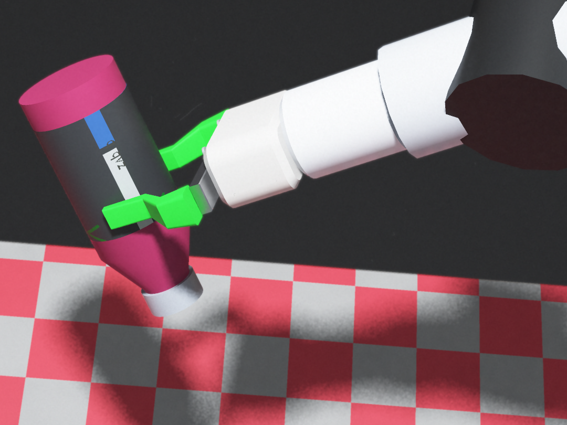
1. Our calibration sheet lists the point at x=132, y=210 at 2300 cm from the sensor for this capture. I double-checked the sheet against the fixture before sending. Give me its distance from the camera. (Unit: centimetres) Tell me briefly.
Roughly 72.9 cm. The 2300 cm figure must have the wrong number or unit.
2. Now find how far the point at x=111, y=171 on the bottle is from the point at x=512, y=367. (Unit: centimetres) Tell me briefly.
40.9 cm or so.
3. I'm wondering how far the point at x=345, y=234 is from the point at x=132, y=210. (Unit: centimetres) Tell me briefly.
Roughly 135.5 cm in a straight line.
